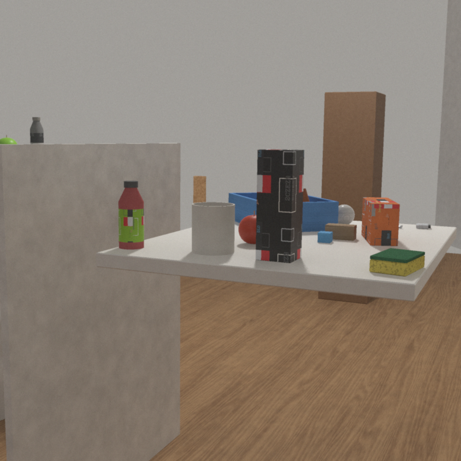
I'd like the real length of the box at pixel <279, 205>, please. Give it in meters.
It measures roughly 0.21 meters.

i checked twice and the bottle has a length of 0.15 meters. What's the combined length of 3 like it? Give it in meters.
Going by the figure you gave, it's 0.45 meters.

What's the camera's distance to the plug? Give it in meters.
The depth is 1.81 meters.

